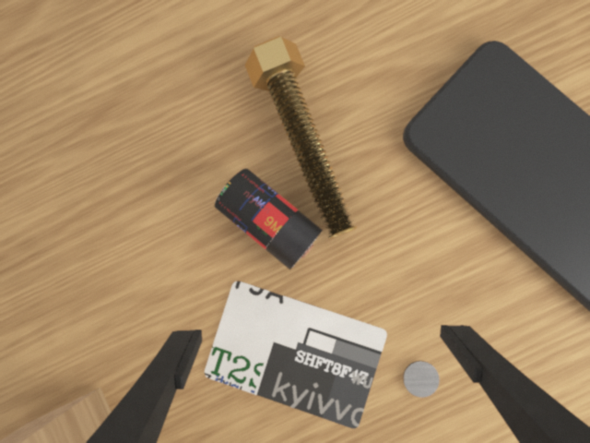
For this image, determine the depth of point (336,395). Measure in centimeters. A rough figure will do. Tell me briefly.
Around 20 centimeters.
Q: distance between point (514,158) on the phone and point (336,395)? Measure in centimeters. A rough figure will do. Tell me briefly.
15 centimeters or so.
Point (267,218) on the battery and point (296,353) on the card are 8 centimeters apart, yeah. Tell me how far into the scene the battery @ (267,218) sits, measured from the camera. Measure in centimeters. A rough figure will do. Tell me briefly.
That's 19 centimeters.
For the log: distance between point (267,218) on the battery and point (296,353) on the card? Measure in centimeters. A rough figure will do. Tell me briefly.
That's given as 8 centimeters.
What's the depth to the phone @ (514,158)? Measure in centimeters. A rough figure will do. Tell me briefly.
21 centimeters.
